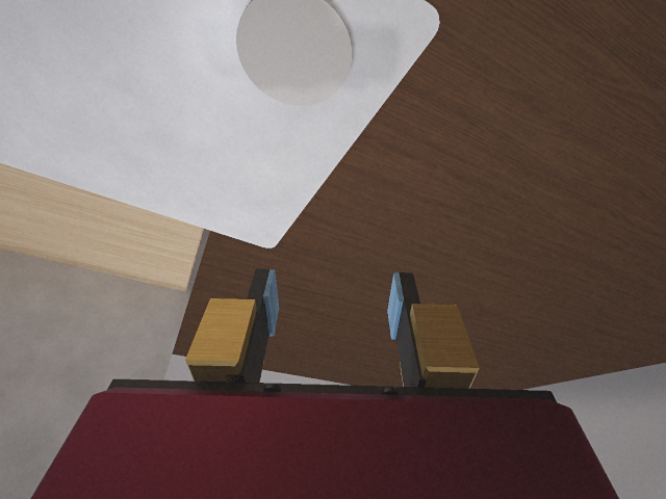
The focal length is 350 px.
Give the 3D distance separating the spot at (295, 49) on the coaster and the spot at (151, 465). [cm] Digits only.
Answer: 29
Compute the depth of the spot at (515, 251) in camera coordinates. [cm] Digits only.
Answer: 196.2
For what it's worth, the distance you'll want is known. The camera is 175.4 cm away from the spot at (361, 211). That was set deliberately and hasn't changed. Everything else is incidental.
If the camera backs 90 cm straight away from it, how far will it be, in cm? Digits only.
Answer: 265.4
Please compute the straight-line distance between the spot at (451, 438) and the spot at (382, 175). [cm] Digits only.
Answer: 150.8
